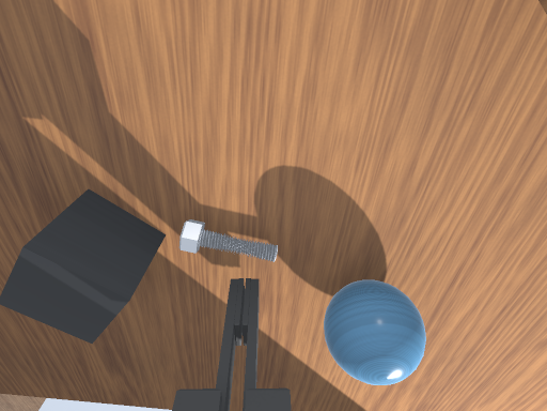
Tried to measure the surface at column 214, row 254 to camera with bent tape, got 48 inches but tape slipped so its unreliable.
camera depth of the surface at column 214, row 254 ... 6 inches
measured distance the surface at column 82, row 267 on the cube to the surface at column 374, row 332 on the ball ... 4 inches
